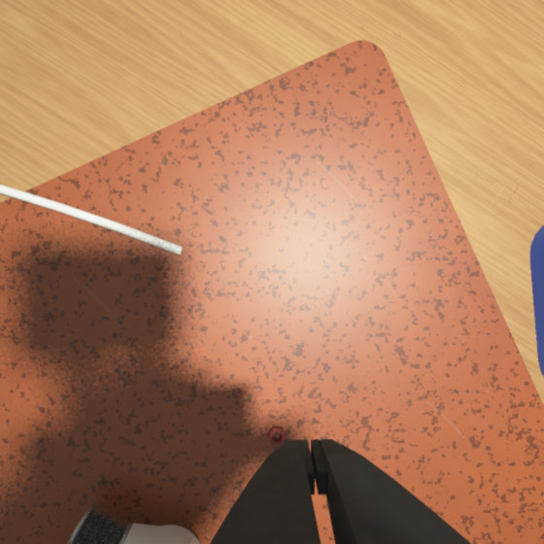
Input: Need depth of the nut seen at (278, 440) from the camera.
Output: The nut seen at (278, 440) sits about 10.5 inches away.
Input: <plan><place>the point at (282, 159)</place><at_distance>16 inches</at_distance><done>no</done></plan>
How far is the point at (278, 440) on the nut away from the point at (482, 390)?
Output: It's about 5.1 inches.
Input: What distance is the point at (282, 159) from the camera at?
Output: Looks like 10.6 inches.
